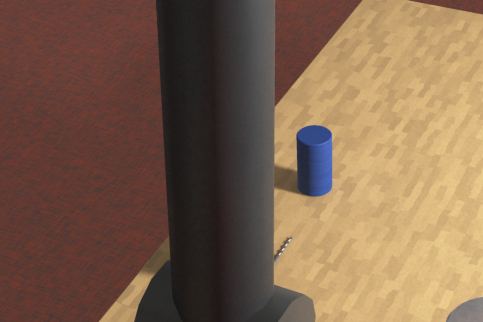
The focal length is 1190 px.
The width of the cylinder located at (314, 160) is 0.036 m.
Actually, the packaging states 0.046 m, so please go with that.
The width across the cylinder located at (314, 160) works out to 0.046 m.
